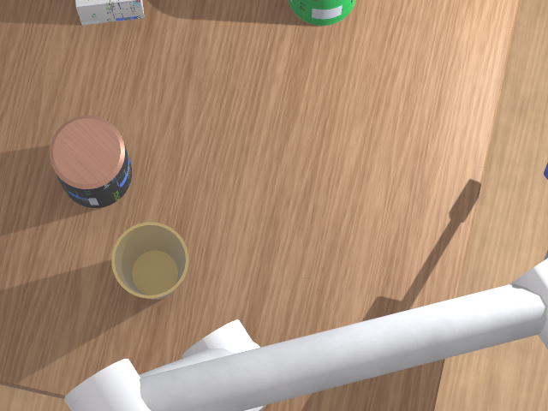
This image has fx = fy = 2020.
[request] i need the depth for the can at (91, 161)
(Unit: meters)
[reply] around 1.97 meters
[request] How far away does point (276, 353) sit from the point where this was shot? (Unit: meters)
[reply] around 1.73 meters
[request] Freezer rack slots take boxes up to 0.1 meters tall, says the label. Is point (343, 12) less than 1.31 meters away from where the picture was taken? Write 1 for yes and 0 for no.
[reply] 0
